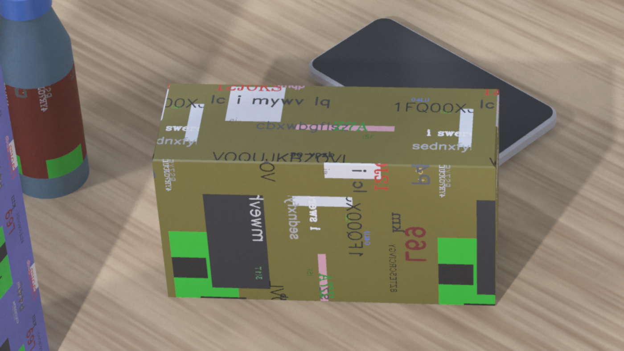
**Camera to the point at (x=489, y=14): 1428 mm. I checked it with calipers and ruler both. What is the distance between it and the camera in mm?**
1428 mm

